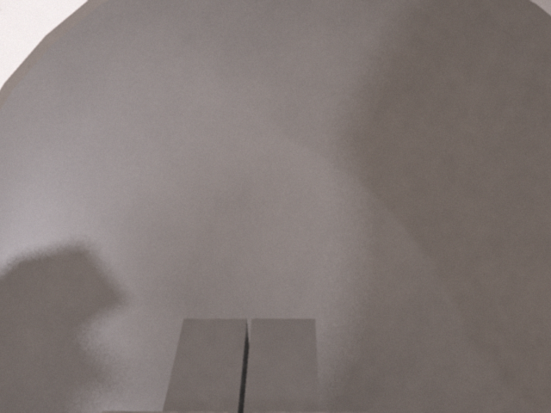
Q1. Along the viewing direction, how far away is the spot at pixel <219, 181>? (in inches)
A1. 6

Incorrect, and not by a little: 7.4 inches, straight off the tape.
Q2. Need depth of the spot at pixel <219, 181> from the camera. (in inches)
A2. 7.4

